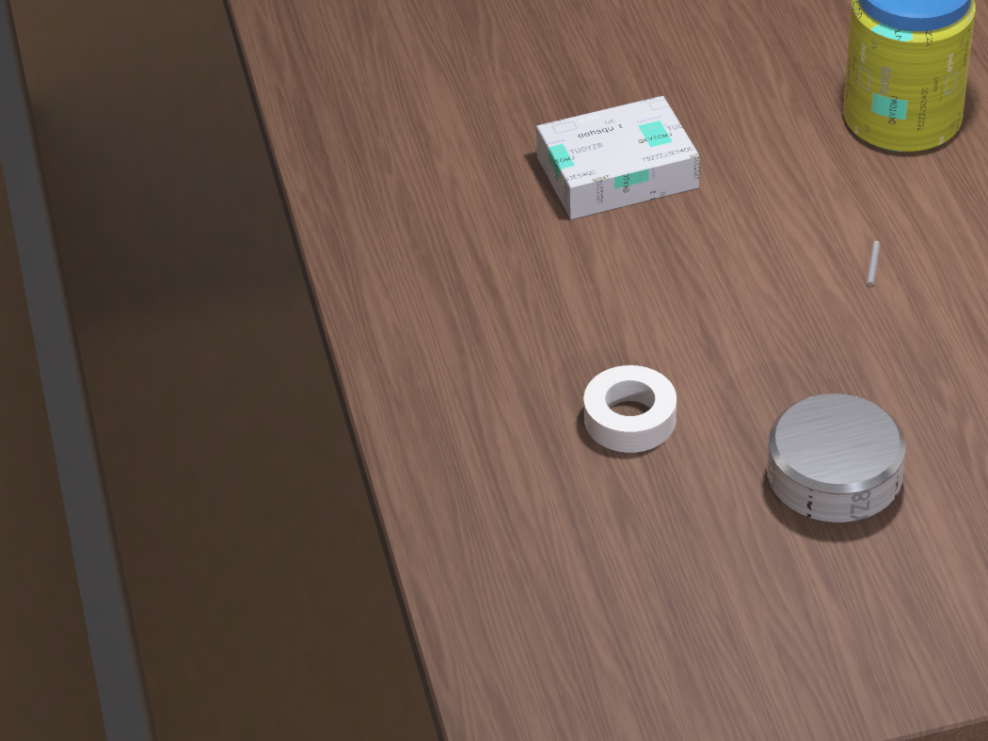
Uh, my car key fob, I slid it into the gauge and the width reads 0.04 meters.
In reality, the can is 0.08 meters wide.
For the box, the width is 0.1 meters.
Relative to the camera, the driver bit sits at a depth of 1.78 meters.
